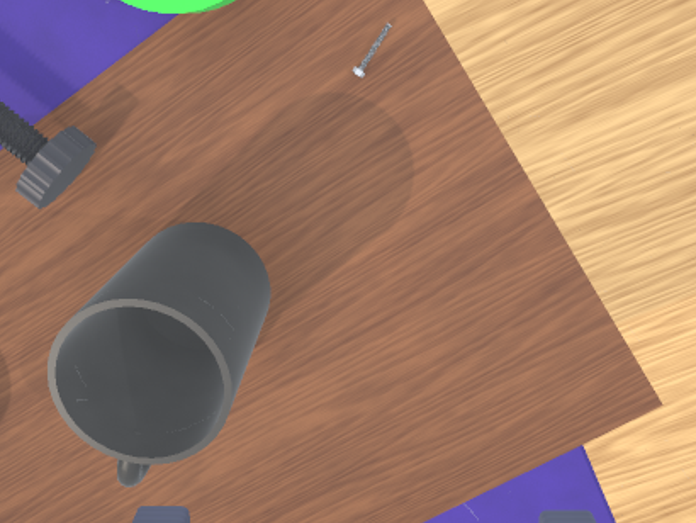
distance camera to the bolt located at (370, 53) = 30.6 centimeters.
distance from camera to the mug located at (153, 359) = 33.4 centimeters.
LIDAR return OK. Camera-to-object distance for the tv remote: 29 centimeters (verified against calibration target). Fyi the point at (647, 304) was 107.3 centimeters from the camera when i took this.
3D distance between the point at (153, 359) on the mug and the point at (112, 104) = 11.9 centimeters.
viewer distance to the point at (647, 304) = 107.3 centimeters.
